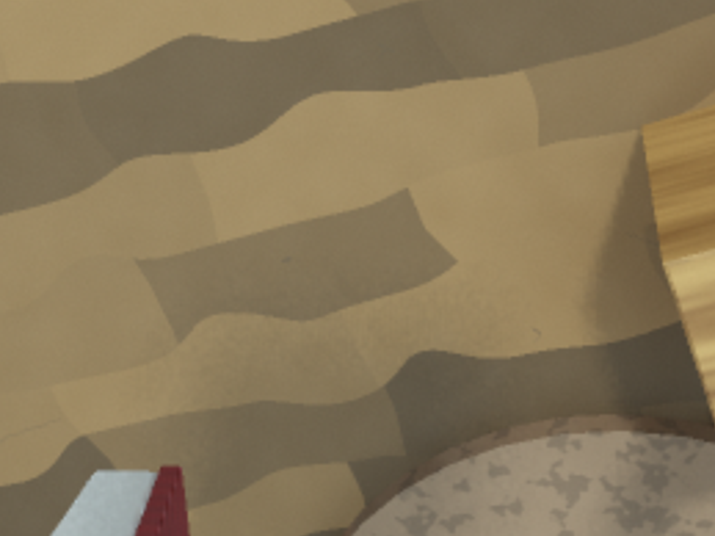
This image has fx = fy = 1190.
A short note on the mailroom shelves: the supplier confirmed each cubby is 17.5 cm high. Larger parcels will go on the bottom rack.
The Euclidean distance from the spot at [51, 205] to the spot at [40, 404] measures 3.5 cm.
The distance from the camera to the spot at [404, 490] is 18.3 cm.
